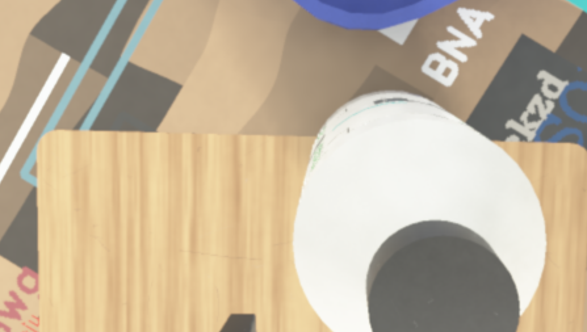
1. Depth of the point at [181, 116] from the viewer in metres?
Approximately 0.303 m
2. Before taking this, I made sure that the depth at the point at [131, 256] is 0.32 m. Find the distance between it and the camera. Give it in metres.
0.32 m
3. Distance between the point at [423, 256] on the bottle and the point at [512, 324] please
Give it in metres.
Approximately 0.023 m
